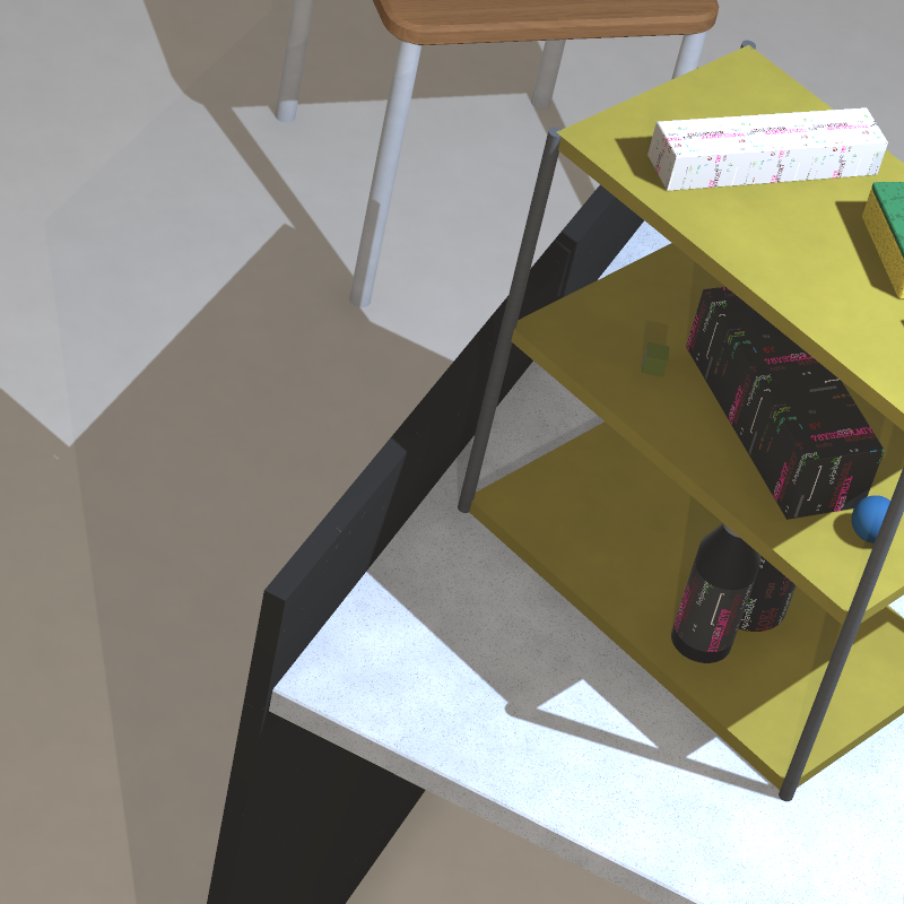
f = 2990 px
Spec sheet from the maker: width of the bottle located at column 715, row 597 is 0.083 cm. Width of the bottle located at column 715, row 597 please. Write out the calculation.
0.083 cm can't be right, so I'll go by the picture.
Depth ≈ 260.0 cm
Edges: (687, 585), (746, 604)
Apparent size = √((746 - 687)² + (604 - 585)²) = 62 px
Physical size = depth · apparent size / focal length = 260.0 · 62 / 2990 = 5.4 cm
